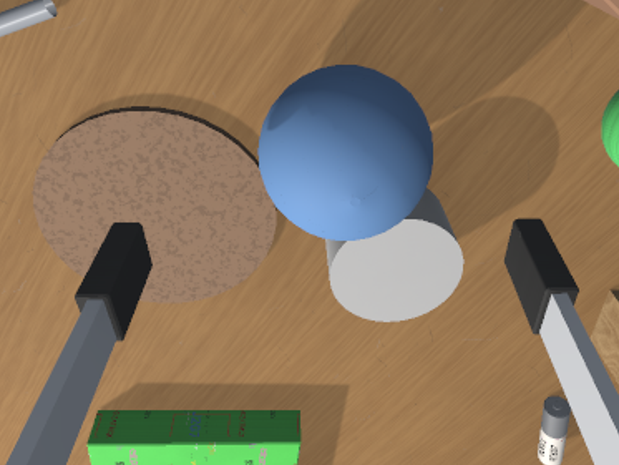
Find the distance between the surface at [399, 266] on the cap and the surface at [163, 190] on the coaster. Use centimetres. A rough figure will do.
9 centimeters.
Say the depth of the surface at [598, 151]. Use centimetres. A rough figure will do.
21 centimeters.
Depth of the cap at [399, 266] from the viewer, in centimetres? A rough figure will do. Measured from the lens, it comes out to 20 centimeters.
20 centimeters.
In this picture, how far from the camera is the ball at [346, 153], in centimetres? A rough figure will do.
14 centimeters.
